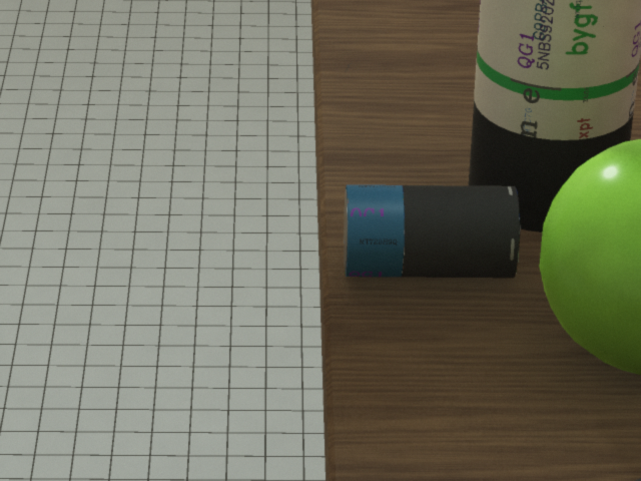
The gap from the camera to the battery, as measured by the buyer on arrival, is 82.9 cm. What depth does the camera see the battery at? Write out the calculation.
Depth ≈ 82.9 cm, as given
So the depth is 82.9 cm.
